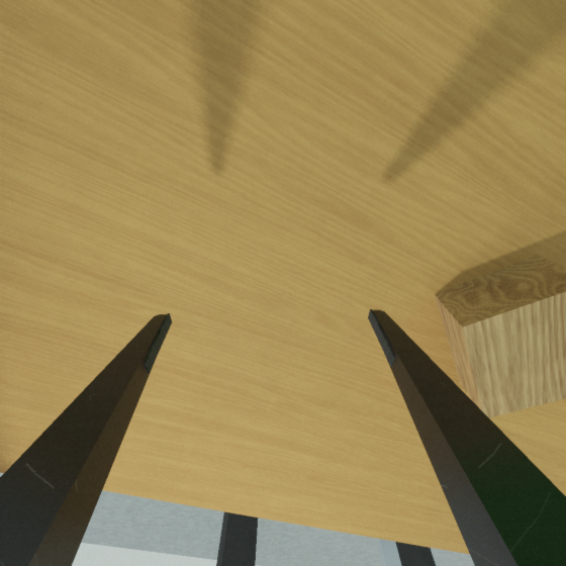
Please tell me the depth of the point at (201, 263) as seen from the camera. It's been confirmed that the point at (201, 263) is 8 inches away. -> 8 inches
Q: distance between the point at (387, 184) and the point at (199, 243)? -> 5.3 inches
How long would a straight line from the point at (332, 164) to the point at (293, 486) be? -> 18.3 inches
